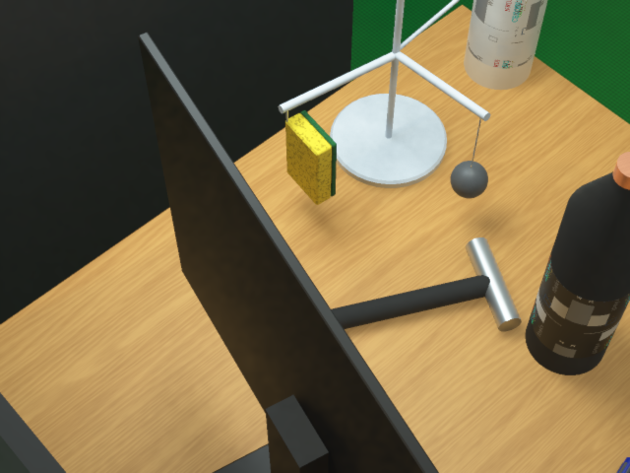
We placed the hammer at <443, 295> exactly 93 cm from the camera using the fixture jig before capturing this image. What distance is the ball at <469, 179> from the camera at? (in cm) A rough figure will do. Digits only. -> 93
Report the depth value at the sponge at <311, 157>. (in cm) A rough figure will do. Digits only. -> 90
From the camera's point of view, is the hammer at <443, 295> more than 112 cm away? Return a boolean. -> false
